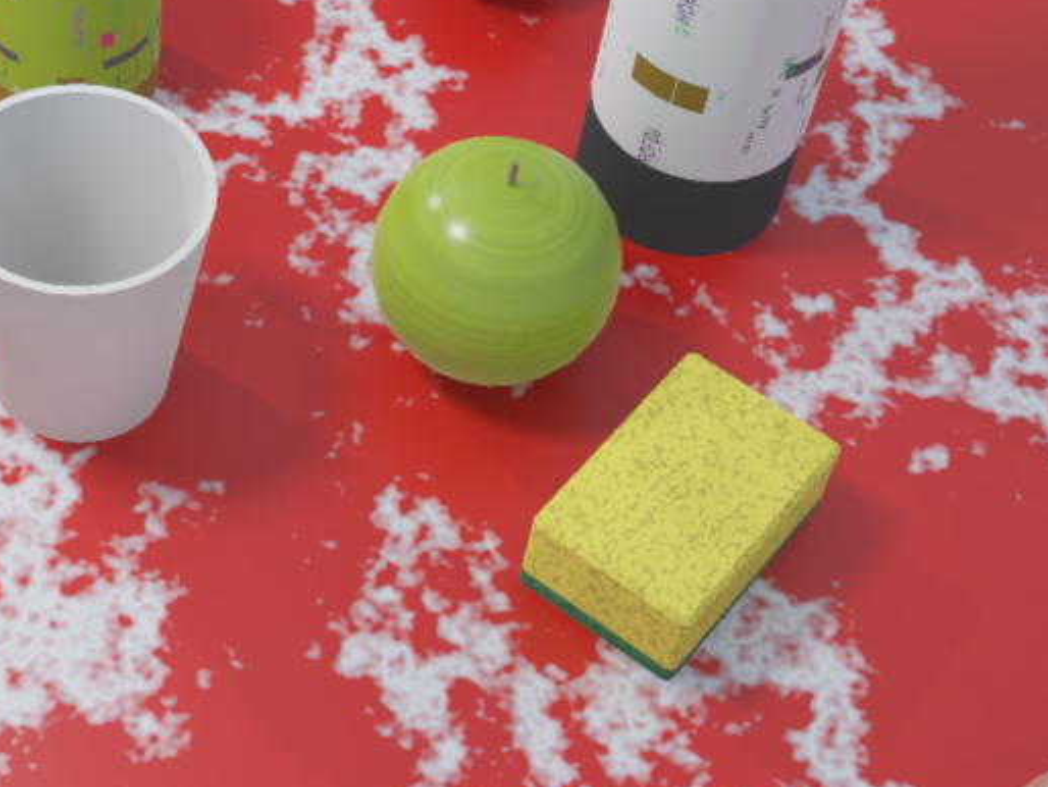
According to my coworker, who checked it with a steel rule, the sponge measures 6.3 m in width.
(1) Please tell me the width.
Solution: That 6.3 m doesn't fit this picture. I'd estimate 6.3 cm.
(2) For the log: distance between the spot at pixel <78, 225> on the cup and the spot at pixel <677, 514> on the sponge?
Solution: Approximately 21.9 cm
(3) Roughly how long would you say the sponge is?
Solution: Approximately 9.5 cm
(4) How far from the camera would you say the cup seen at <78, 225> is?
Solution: Approximately 80.5 cm
